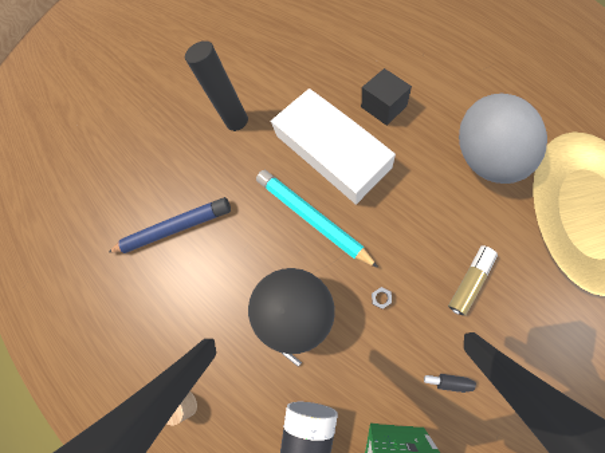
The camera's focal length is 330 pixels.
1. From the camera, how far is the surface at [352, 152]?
8.7 inches
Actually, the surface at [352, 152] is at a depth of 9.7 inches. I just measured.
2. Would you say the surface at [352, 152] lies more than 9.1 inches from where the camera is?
yes
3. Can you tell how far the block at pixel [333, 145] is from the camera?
9.8 inches
